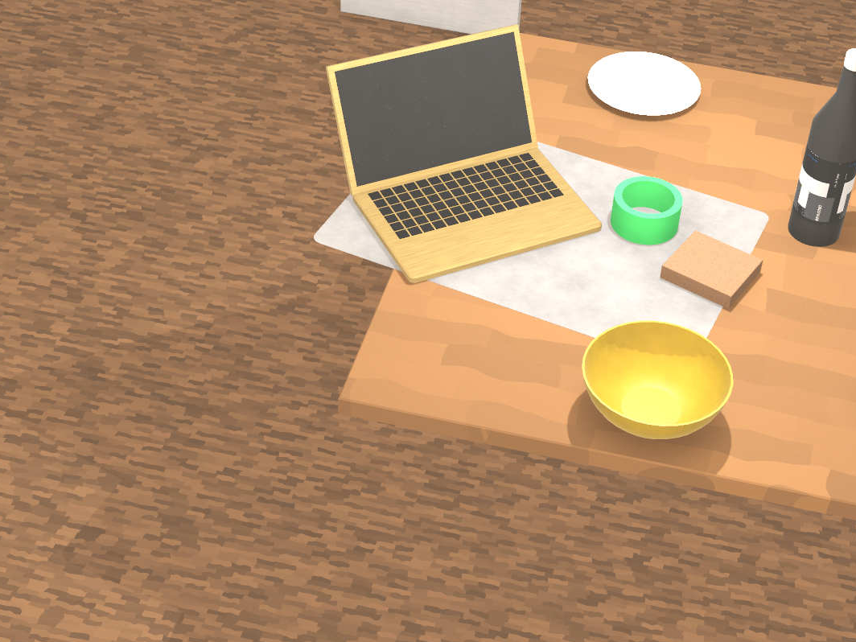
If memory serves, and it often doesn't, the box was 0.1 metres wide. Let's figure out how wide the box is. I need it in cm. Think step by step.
Distance from the camera ~ 222.7 cm
Edge pixels: (674, 252), (747, 285)
Apparent span = sqrt((747 - 674)**2 + (285 - 252)**2) = 80 px
Focal length ~ 1610 px
Physical span = distance from the camera * apparent span / focal length = 222.7 * 80 / 1610 = 11.1 cm
